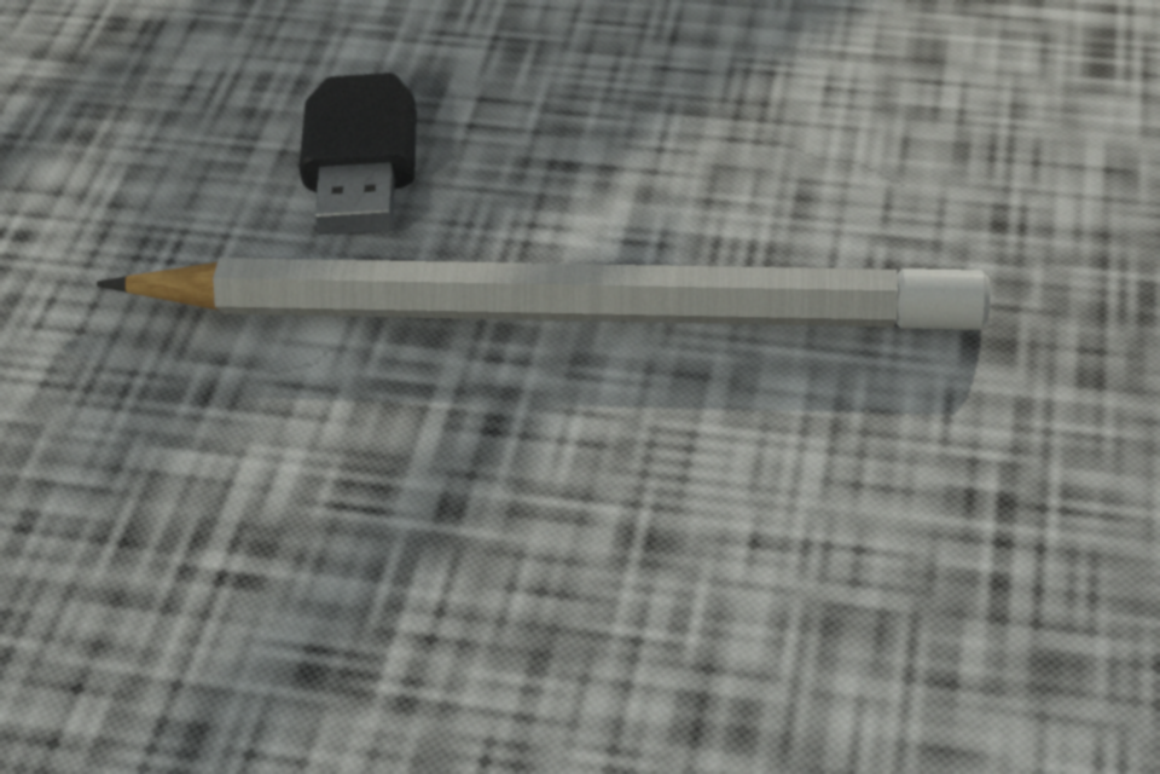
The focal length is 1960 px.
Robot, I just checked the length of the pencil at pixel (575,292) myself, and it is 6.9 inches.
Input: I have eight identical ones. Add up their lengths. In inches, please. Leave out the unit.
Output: 55.2
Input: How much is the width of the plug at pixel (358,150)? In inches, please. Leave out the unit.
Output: 0.9
